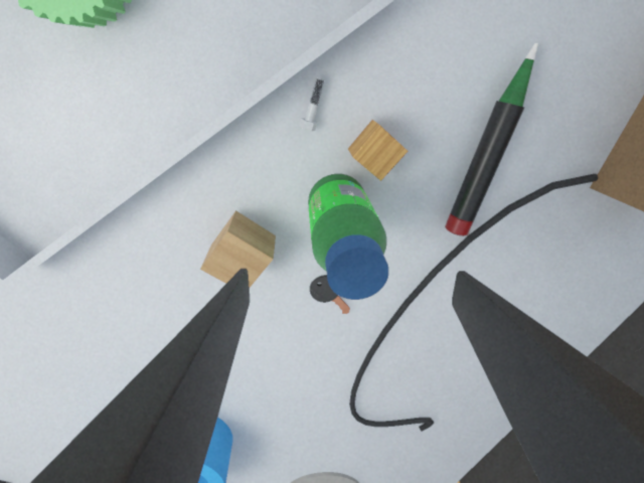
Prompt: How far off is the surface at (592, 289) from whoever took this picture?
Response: 306 millimeters.

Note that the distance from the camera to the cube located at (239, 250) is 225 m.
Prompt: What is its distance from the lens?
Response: Roughly 225 millimeters. The 225 m figure must have the wrong number or unit.

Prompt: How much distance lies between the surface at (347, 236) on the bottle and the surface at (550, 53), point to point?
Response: 180 millimeters.

